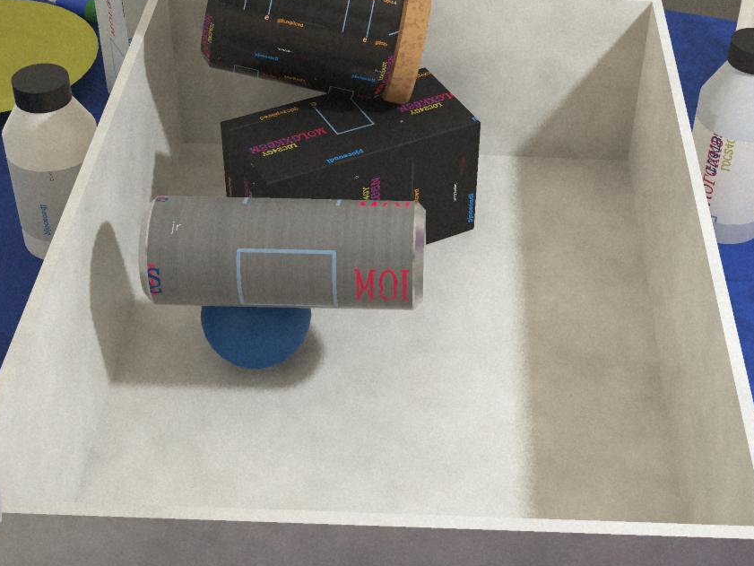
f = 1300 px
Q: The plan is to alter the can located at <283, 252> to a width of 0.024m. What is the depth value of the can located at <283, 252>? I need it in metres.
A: 0.609m.
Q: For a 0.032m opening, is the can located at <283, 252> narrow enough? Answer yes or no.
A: No.
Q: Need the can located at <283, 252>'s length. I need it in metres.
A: 0.133m.
